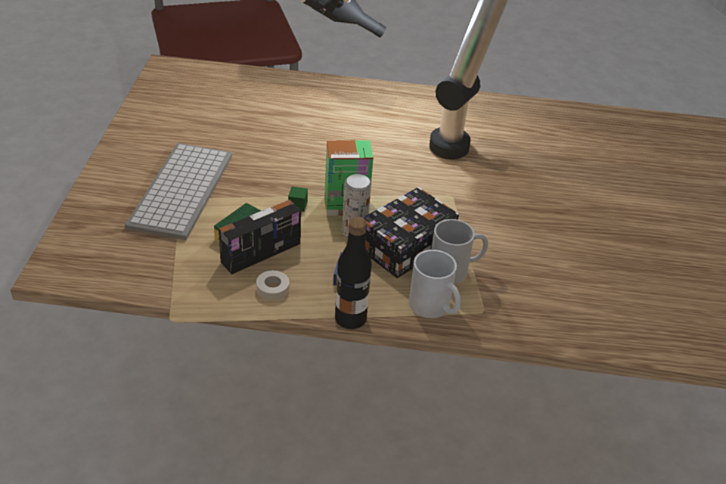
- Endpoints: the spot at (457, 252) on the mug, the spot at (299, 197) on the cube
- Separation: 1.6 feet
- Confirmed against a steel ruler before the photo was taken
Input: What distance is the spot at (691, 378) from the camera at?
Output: 6.8 feet
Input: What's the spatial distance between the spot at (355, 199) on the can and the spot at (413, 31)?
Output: 10.1 feet
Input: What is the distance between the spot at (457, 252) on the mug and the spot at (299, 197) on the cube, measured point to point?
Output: 1.6 feet
